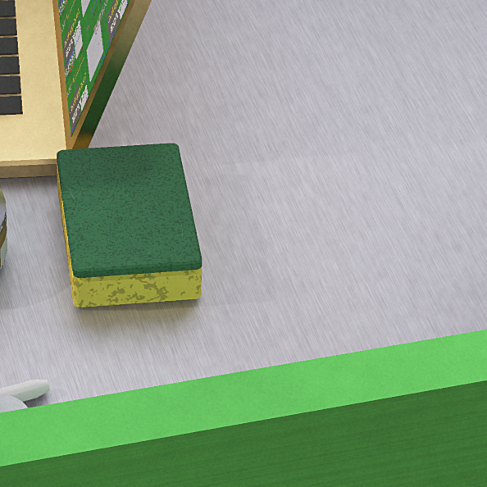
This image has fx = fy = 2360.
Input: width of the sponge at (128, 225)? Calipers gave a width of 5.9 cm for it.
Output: 5.9 cm
